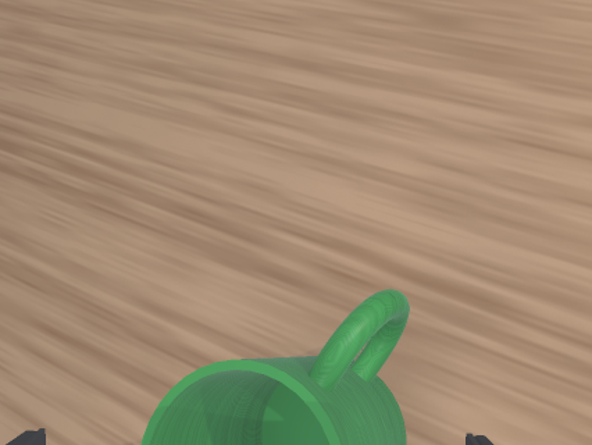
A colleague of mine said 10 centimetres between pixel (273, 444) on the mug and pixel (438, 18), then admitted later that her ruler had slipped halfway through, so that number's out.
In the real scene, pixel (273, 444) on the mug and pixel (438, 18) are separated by 21 centimetres, point to point.
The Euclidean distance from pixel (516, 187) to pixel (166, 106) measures 19 centimetres.
